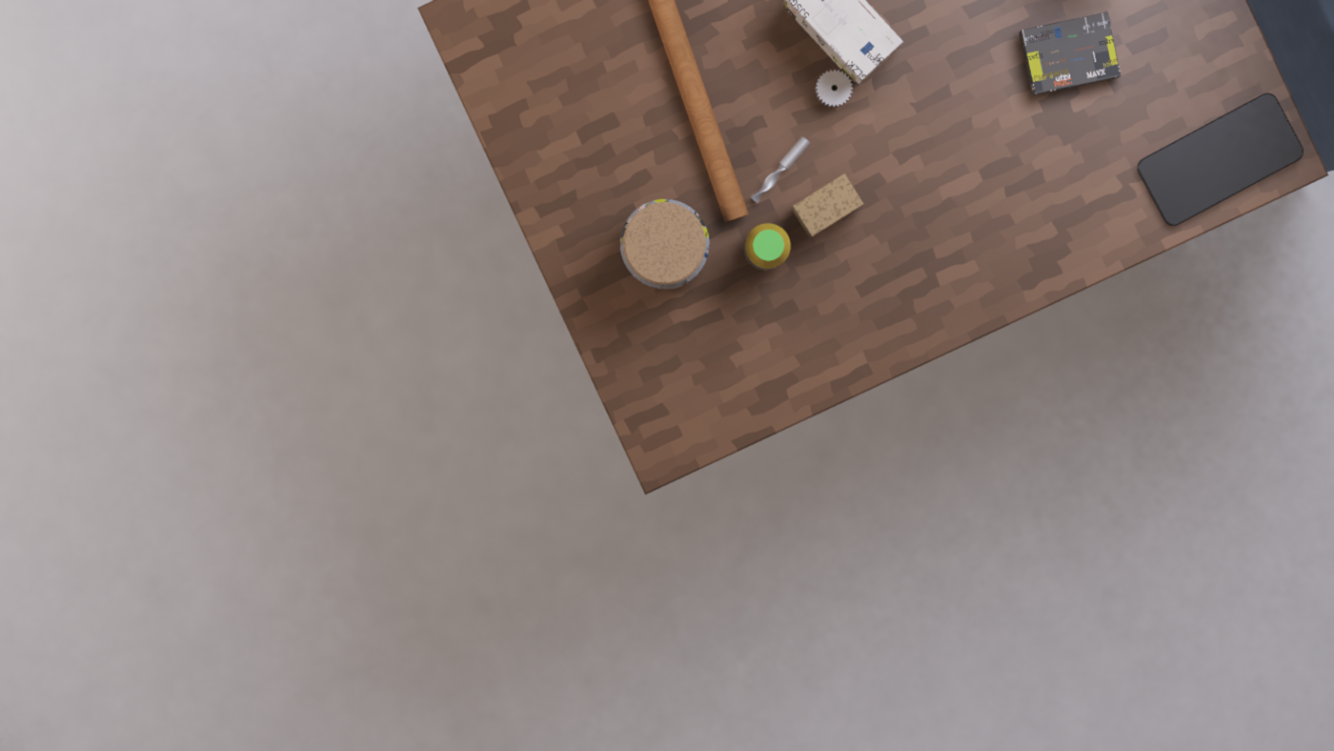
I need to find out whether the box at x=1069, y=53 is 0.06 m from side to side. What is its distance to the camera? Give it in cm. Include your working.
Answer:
Physical span ≈ 9.0 cm
Edges: (1025, 63), (1114, 44)
Apparent span = √((1114 − 1025)² + (63 − 44)²) = 91 px
Focal length ≈ 3450 px
Depth = focal length × physical span / apparent span = 3450 × 9.0 / 91 = 341.2 cm
